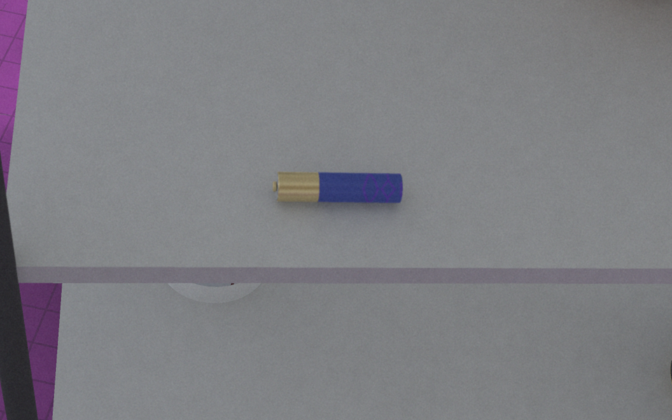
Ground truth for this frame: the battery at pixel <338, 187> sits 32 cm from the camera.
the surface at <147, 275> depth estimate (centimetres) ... 31
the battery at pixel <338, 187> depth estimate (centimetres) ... 32
